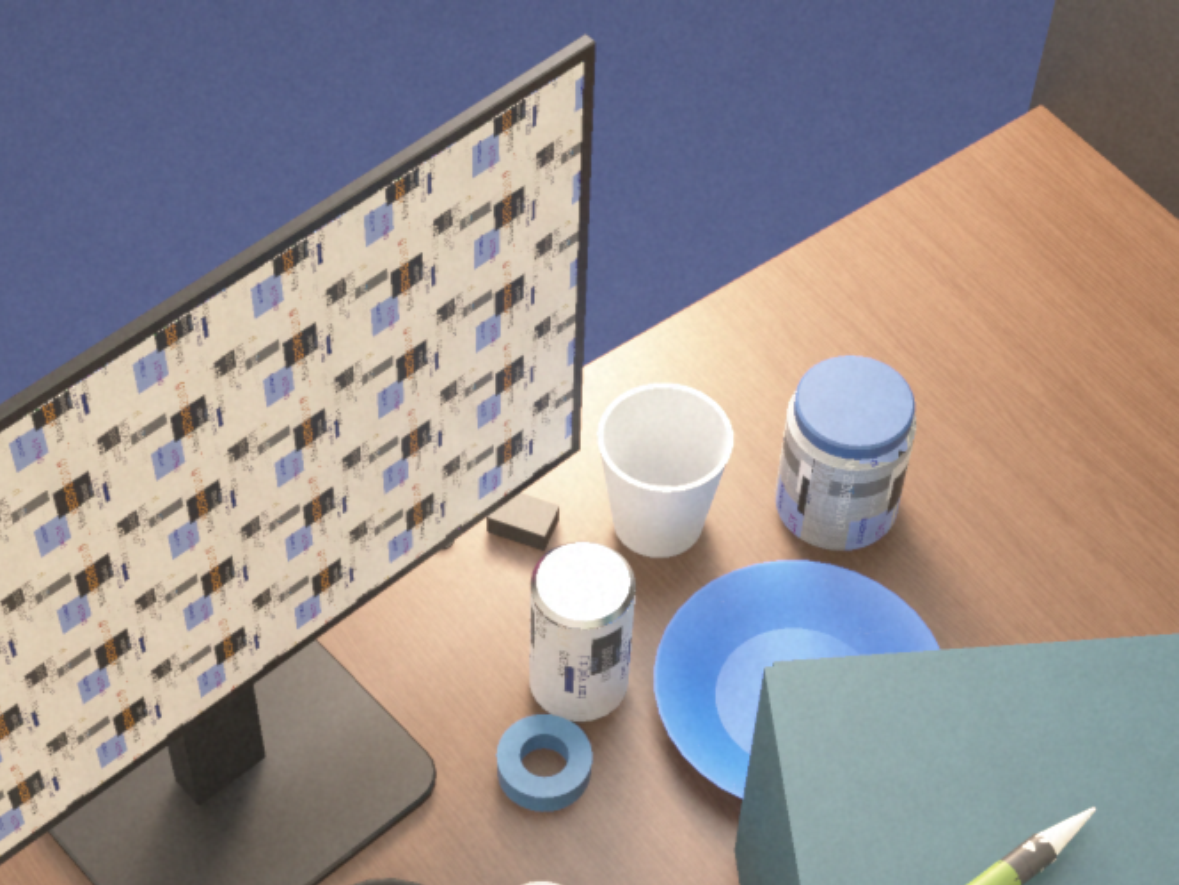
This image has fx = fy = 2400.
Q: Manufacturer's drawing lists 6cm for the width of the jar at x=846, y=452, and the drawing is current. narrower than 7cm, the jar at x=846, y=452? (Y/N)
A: Y.
